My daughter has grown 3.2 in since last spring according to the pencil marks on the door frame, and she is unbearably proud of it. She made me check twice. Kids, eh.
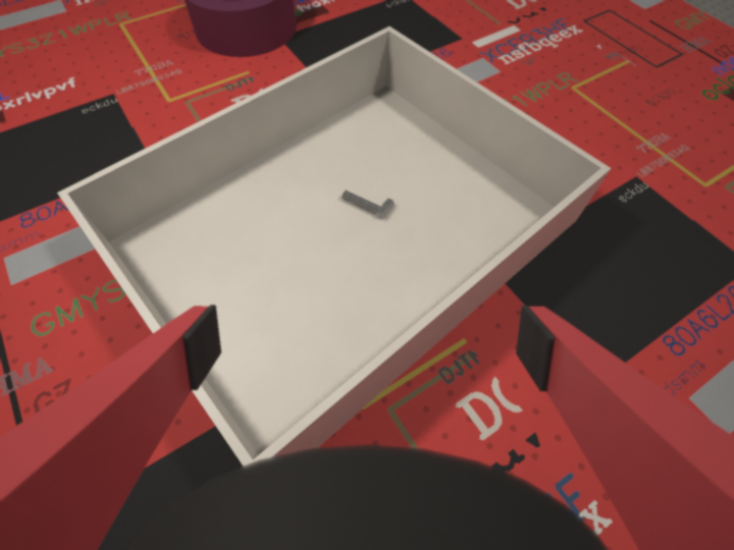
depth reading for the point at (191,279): 12.9 in
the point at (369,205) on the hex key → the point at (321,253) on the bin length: 2.2 in
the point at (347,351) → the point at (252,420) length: 2.9 in
